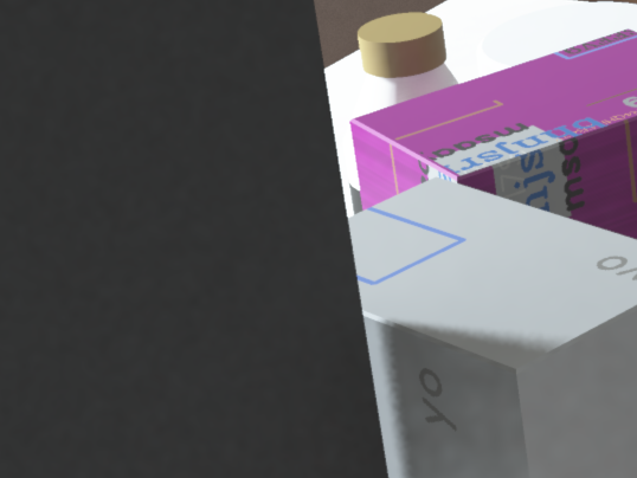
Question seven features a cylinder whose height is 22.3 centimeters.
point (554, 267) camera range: 61.2 centimeters
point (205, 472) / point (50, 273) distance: 6.9 centimeters
